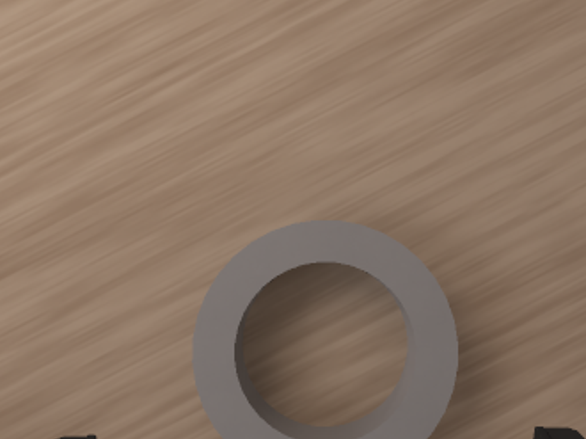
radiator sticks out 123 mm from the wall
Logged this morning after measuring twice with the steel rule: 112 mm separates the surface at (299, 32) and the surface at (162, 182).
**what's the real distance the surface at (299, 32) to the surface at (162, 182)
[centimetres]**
11.2 centimetres

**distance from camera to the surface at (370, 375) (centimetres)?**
~30.3 centimetres

